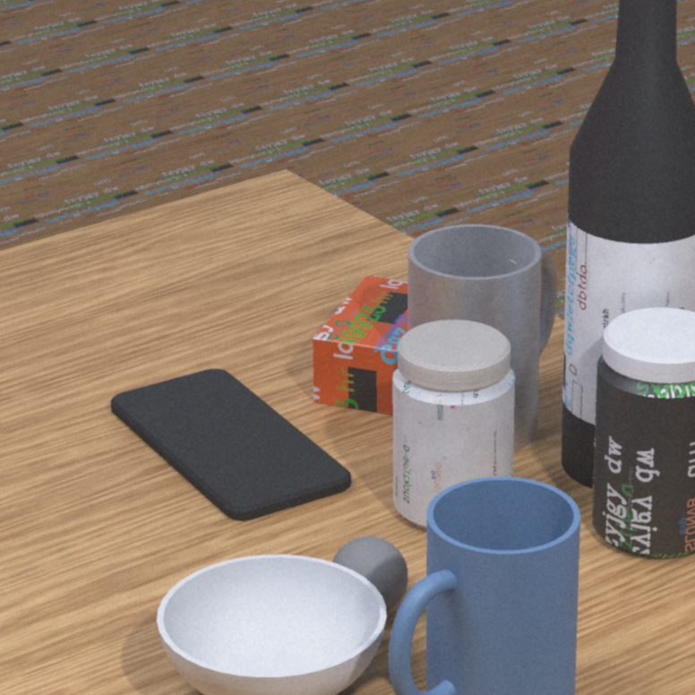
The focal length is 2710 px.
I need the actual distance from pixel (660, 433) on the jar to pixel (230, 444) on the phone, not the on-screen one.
Straight line: 0.3 m.
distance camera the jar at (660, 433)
Roughly 1.4 m.
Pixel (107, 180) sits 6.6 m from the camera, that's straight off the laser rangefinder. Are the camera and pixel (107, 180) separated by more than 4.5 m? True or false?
True.
